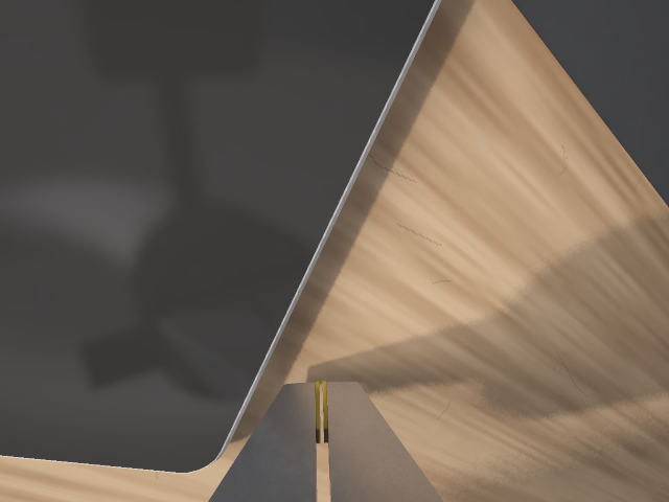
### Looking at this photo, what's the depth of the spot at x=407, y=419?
148mm

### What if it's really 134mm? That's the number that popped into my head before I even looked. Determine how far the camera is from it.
148mm

